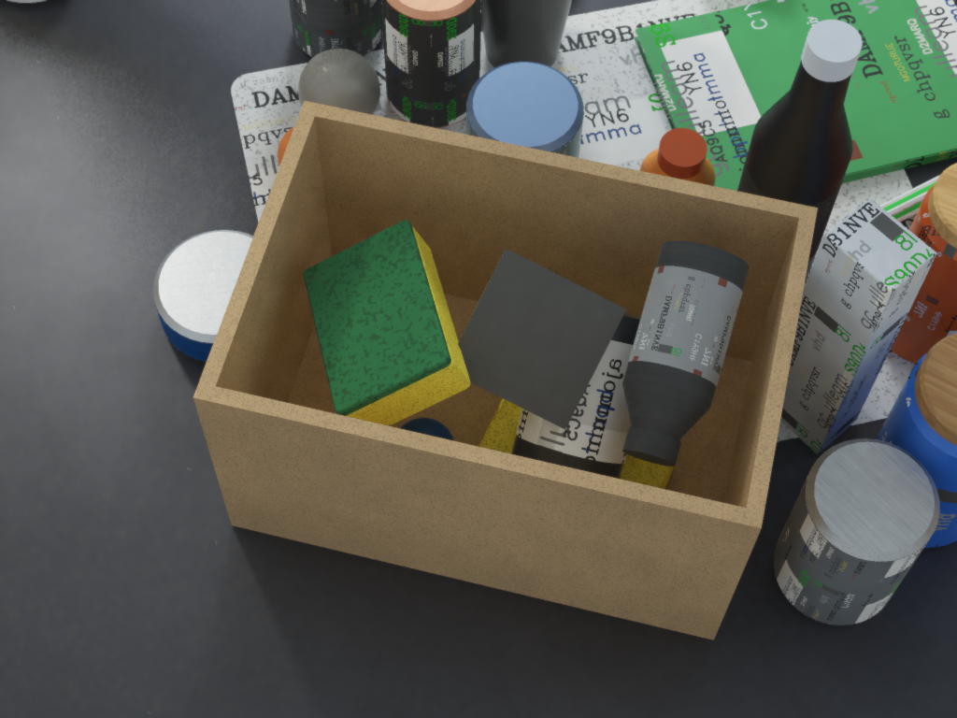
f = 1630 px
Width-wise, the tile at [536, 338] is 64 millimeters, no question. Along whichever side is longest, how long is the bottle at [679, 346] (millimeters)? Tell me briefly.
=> The span of the bottle at [679, 346] along its longest direction is 103 millimeters.
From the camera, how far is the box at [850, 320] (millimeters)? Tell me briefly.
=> In camera coordinates, the box at [850, 320] has a depth of 767 millimeters.
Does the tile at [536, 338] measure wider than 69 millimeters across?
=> Nope.
